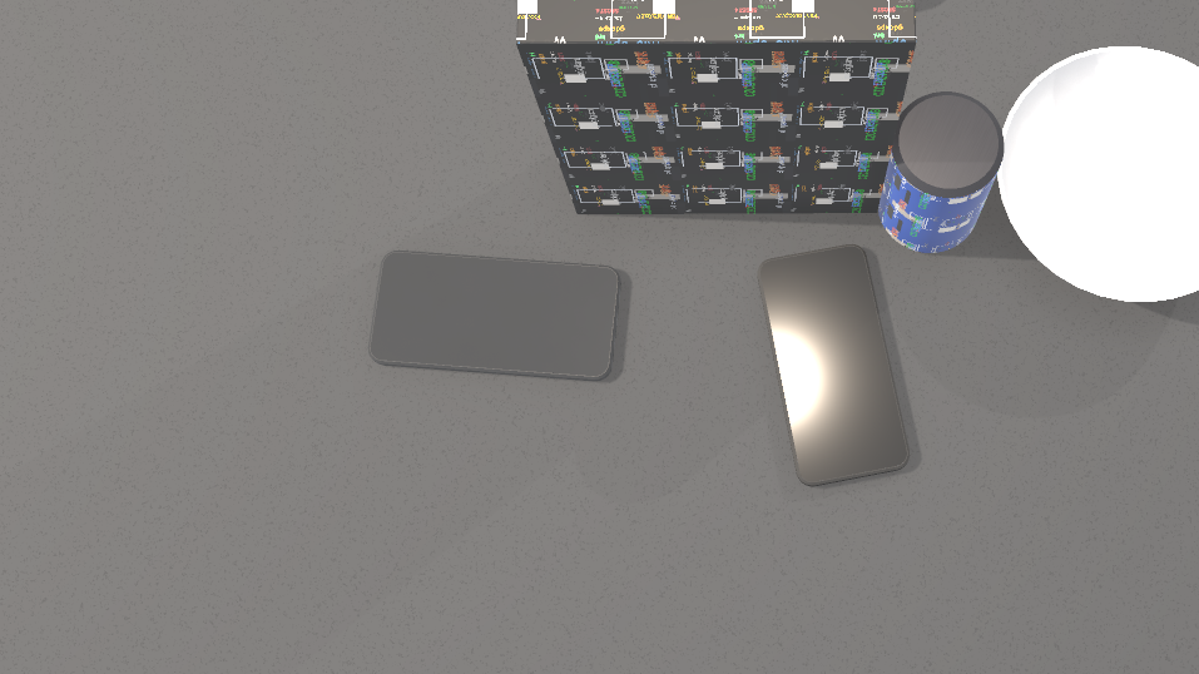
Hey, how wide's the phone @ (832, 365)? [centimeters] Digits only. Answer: 7.1
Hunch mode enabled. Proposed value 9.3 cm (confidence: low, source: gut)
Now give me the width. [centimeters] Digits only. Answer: 7.1
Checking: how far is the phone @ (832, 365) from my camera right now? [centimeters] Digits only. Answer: 100.2
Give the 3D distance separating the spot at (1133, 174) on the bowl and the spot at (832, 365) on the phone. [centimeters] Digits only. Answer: 23.7
